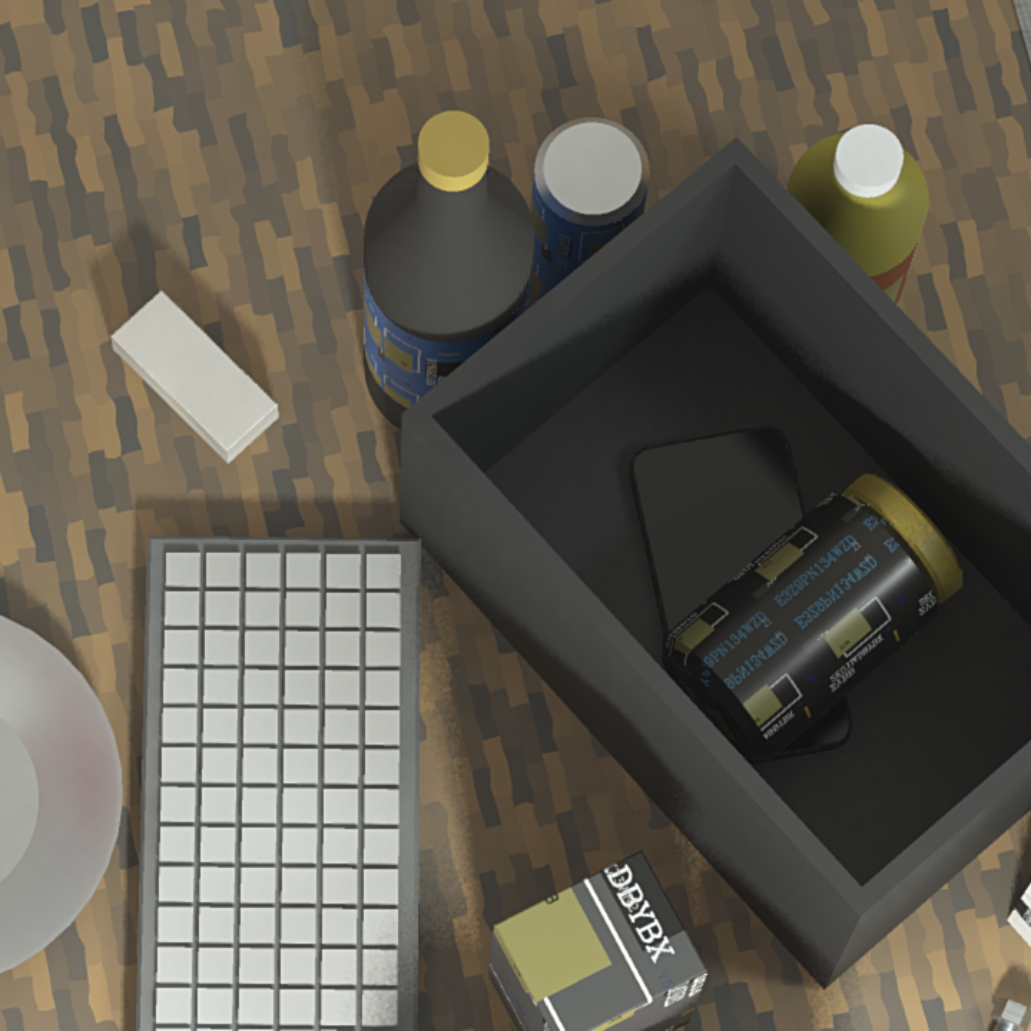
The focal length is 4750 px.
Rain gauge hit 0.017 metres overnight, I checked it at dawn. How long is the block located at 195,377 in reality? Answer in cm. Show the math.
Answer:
Distance: about 227.2 cm
Endpoints: (133, 316), (256, 436)
Size in the image = sqrt((256 - 133)^2 + (436 - 316)^2) = 172 px
Actual size = distance * size in the image / focal length = 227.2 * 172 / 4750 = 8.2 cm
